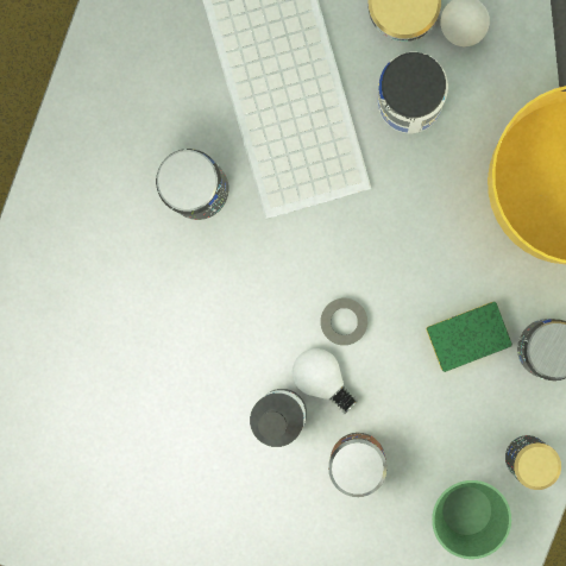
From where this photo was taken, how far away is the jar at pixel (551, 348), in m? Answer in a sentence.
The jar at pixel (551, 348) has a depth from the camera of 1.98 meters.

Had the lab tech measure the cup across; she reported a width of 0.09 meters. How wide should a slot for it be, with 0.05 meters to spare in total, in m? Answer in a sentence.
That comes to 0.14 meters.

